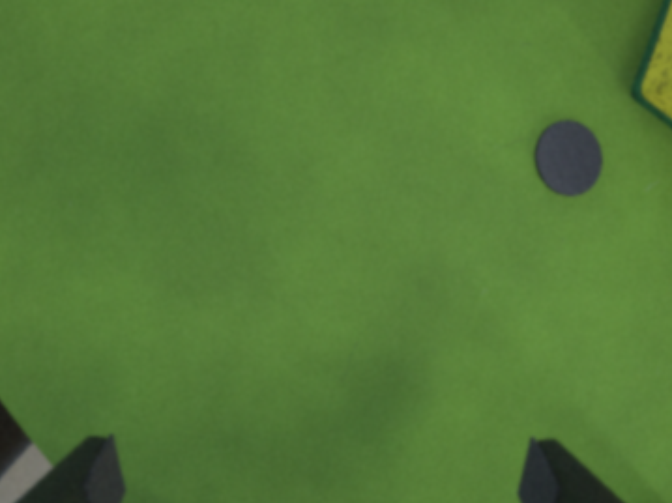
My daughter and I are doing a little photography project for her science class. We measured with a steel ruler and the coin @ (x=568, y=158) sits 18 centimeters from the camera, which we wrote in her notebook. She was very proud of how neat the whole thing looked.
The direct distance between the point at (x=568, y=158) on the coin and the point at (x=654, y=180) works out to 3.8 centimeters.
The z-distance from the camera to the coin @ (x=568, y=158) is 18 centimeters.
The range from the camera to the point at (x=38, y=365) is 17.3 centimeters.
